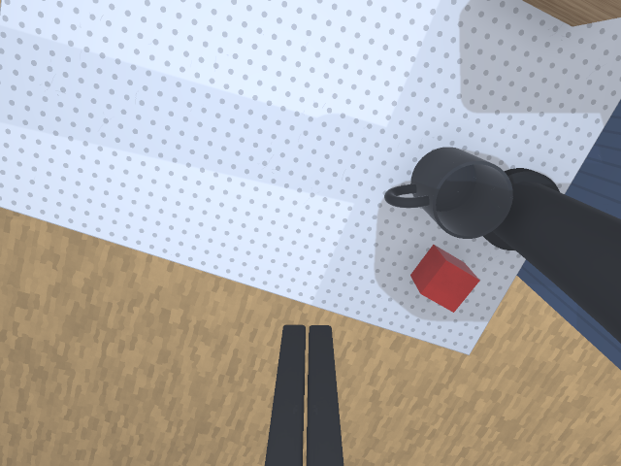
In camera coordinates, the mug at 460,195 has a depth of 45.5 cm.
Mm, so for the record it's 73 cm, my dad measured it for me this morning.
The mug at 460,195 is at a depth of 73 cm.
